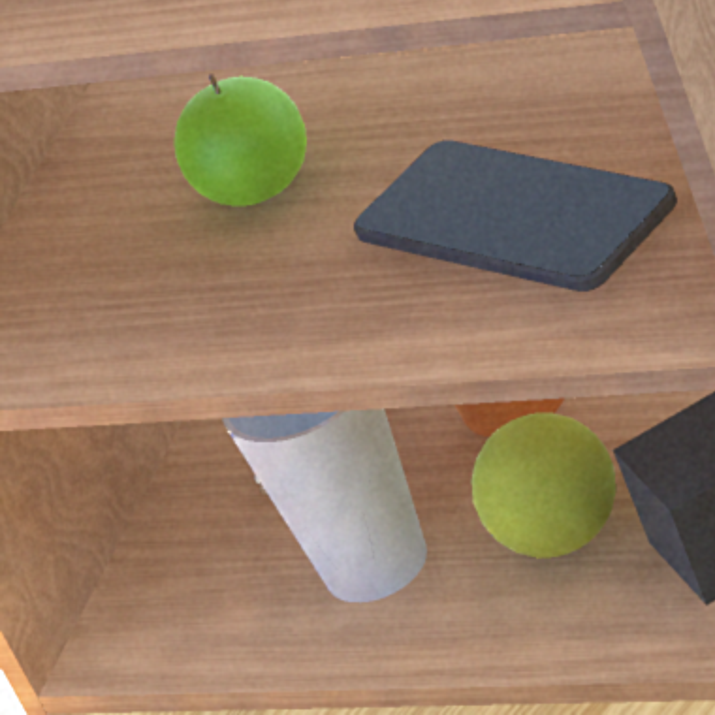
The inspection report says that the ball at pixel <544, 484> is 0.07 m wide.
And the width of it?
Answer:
0.07 m
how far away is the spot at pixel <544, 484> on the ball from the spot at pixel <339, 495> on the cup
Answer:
0.1 m
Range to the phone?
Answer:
1.59 m
